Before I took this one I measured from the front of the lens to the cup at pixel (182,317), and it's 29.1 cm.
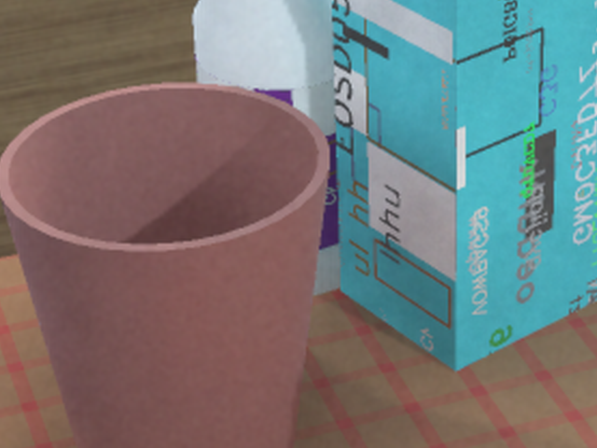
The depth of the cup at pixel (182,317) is 29.1 cm.
